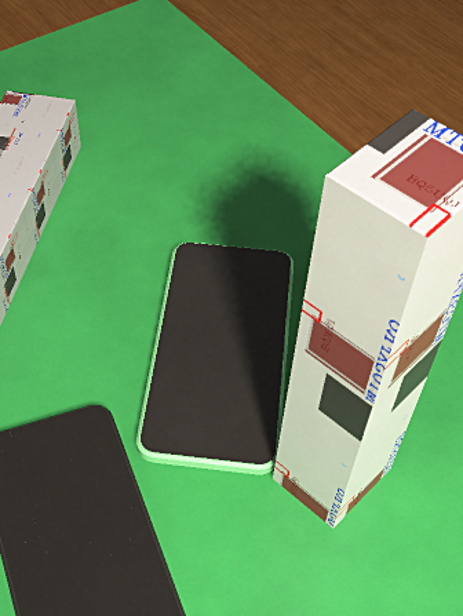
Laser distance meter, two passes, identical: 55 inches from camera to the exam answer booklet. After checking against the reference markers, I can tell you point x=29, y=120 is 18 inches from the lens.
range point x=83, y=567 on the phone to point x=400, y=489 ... 5 inches
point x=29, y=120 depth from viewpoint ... 18 inches
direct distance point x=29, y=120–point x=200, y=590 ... 10 inches
